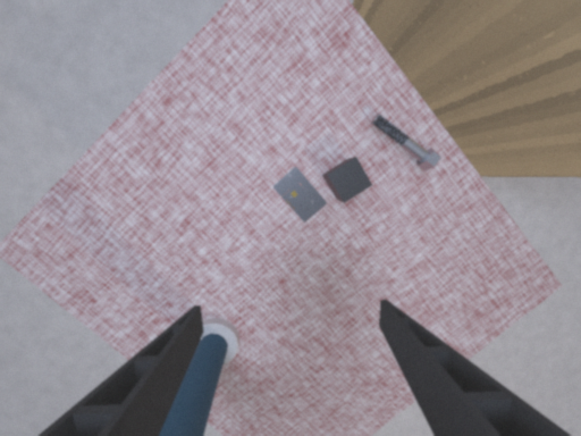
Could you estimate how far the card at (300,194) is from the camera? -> 0.423 metres
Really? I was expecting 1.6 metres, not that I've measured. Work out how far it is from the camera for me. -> 0.423 metres
